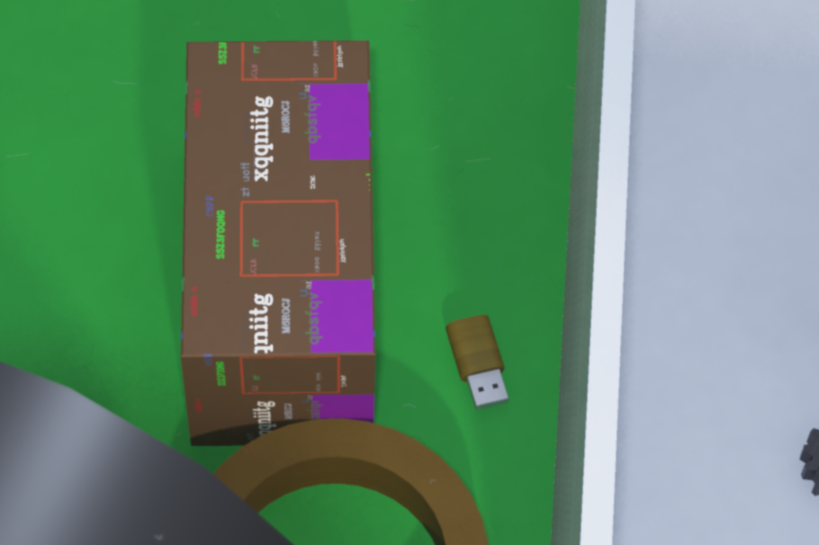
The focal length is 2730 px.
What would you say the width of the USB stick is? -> About 1.6 centimeters.
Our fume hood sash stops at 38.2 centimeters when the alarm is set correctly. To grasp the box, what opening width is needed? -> It's about 6.4 centimeters across.
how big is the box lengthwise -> Somewhere around 13.5 centimeters.
